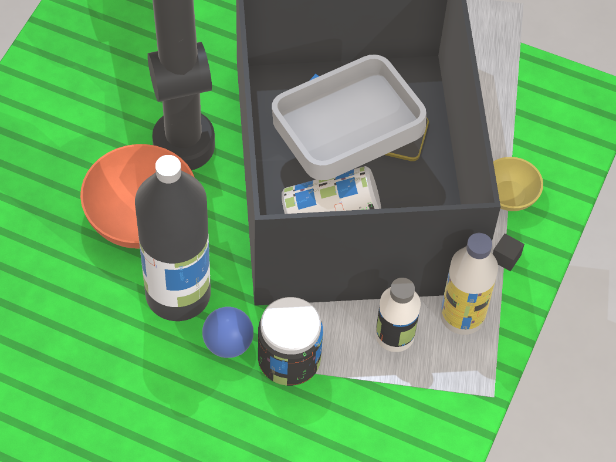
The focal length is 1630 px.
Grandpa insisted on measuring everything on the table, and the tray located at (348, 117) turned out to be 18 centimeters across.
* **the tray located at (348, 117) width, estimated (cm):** 18
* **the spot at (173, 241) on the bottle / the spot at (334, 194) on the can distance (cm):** 27
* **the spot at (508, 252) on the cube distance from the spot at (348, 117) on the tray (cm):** 27
